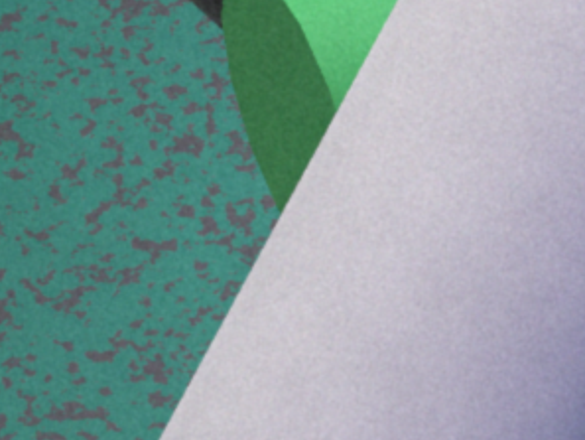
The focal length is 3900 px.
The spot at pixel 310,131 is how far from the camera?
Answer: Around 97.4 cm.
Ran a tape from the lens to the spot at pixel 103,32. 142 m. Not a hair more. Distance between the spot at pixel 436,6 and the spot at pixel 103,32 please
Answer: Just about 93 cm.
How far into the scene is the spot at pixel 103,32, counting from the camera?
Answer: That 142 m doesn't fit this picture. I'd estimate 142 cm.
